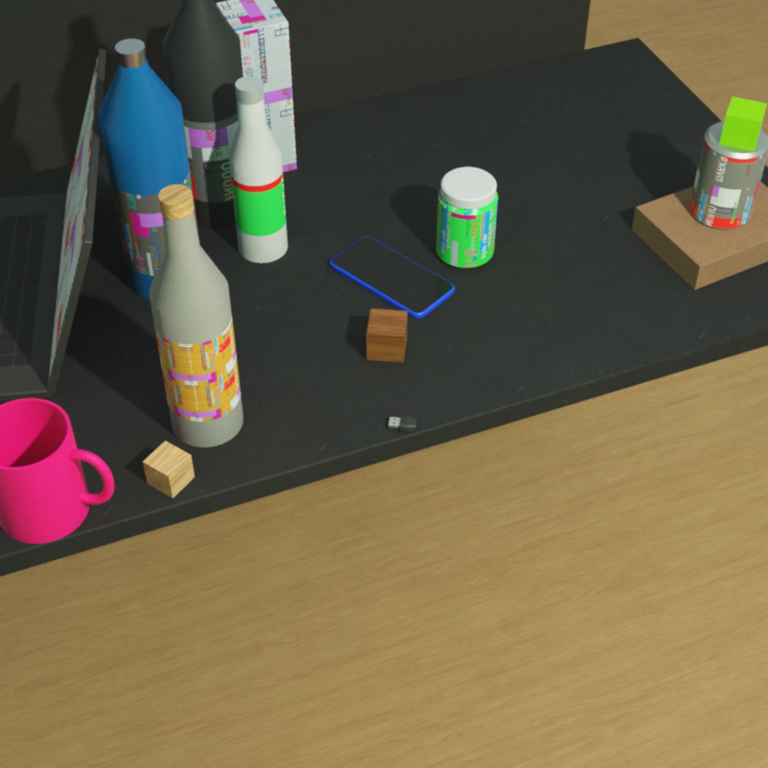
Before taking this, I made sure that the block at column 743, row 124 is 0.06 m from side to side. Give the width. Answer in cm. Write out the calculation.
True span = 6.0 cm, as given
So the width is 6.0 cm.
